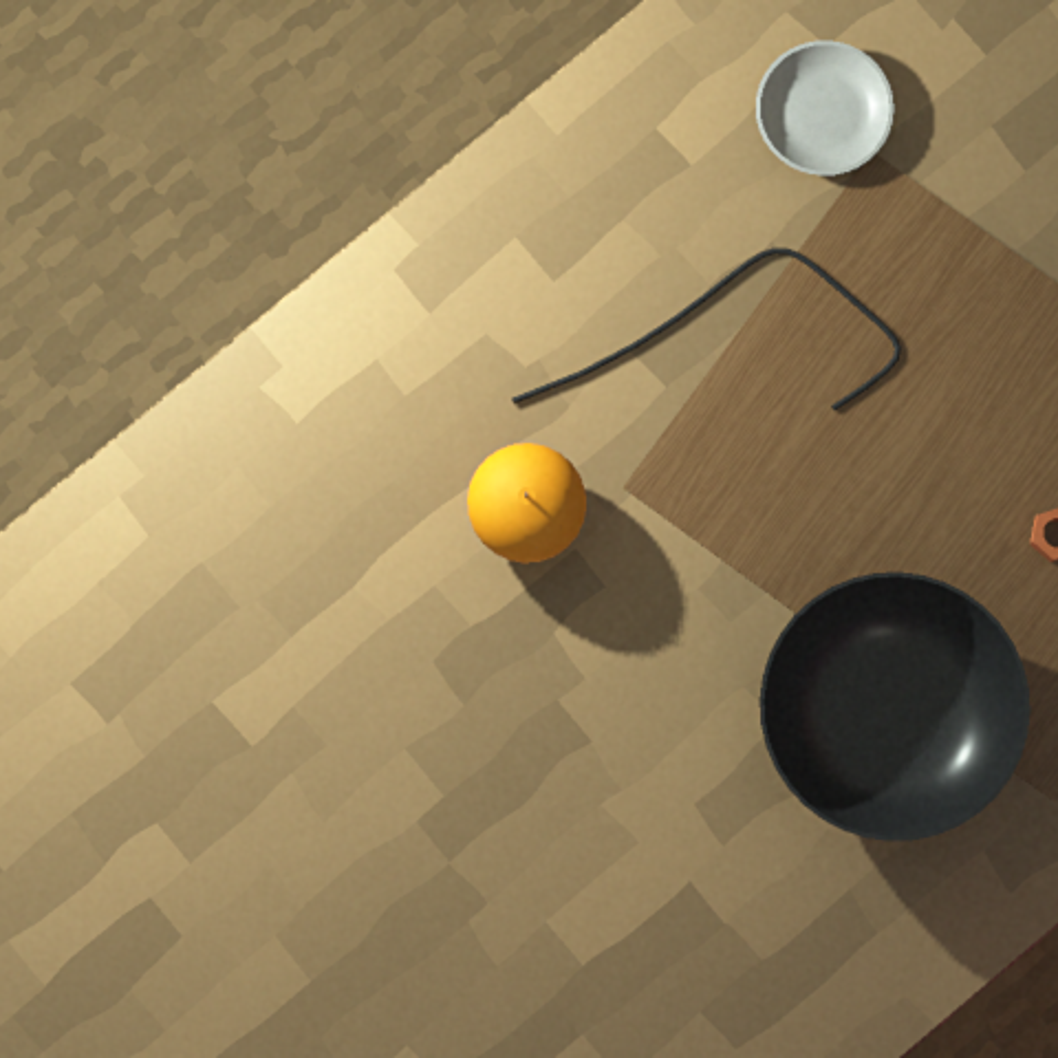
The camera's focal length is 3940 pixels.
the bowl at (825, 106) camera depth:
2.7 m
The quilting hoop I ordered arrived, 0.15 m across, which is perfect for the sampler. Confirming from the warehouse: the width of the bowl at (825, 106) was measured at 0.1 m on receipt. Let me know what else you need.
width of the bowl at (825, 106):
0.1 m
